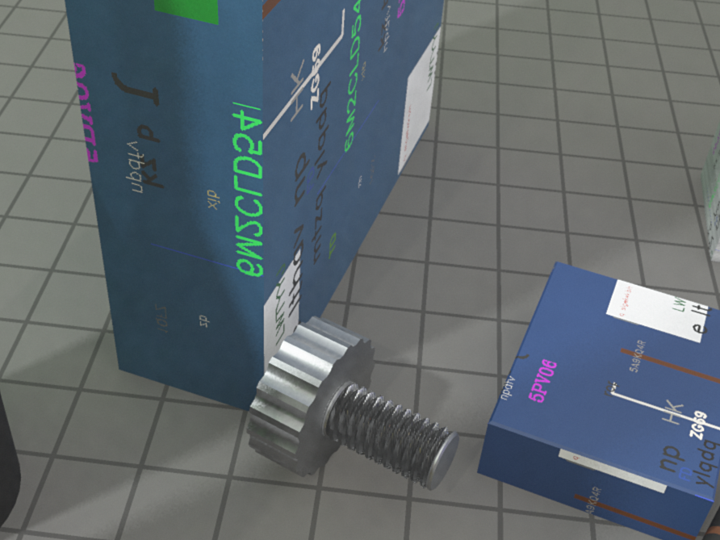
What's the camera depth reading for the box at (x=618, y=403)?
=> 323 millimetres
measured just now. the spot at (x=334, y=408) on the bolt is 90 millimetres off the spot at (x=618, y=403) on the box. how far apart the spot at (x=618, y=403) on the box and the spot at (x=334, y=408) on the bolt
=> 90 millimetres
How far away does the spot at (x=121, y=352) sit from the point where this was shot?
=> 343 millimetres
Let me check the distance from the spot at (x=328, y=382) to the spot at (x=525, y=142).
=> 215 millimetres
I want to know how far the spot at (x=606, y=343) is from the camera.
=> 338 millimetres
